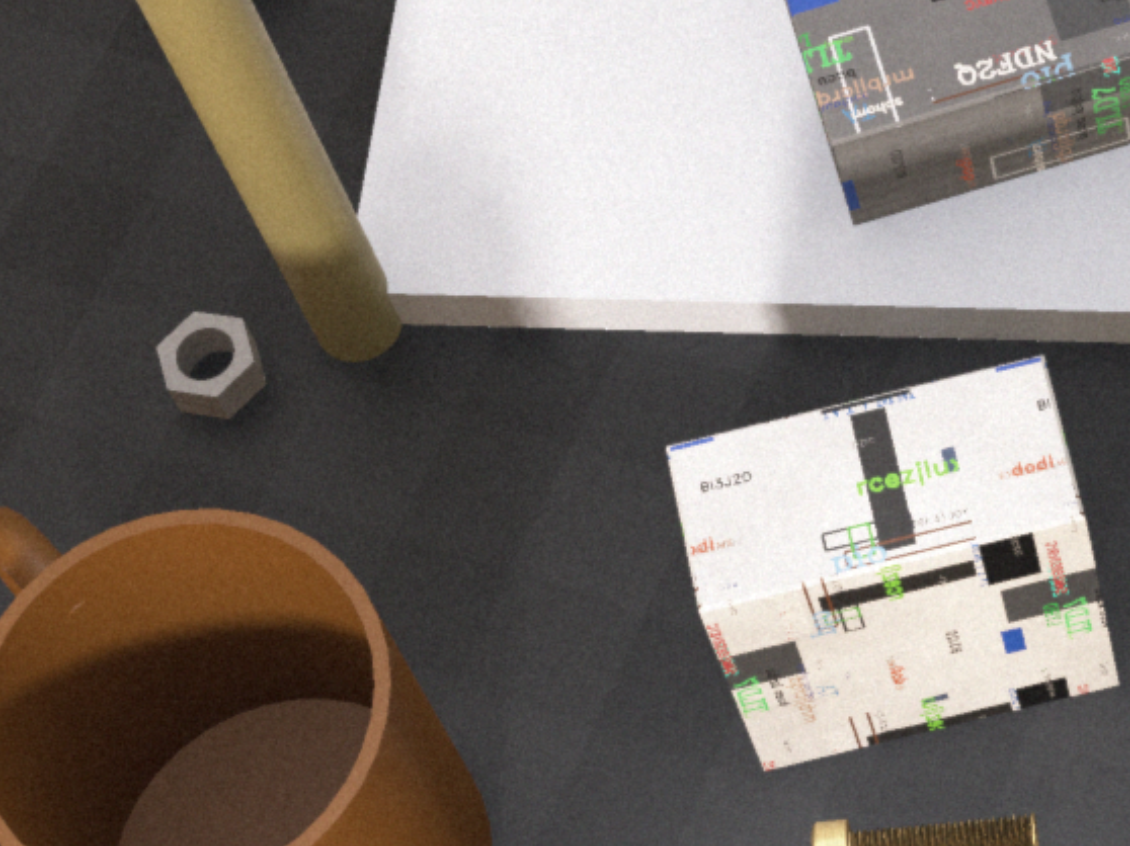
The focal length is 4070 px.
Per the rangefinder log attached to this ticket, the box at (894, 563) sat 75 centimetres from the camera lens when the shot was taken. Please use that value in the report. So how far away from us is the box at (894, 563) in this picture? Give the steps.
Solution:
Depth ≈ 75.0 cm (from the question)
There's nothing to calculate: the depth is 75.0 cm.
